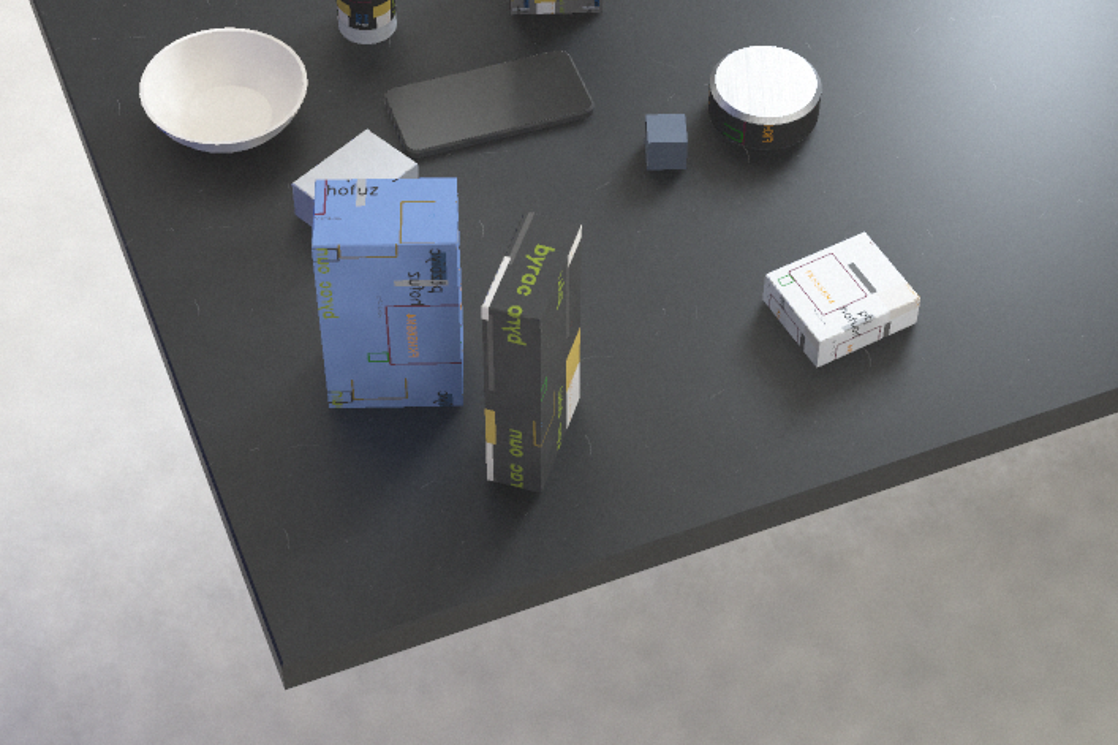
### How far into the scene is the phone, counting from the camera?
188 centimeters

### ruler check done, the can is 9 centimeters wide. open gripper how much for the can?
9 centimeters

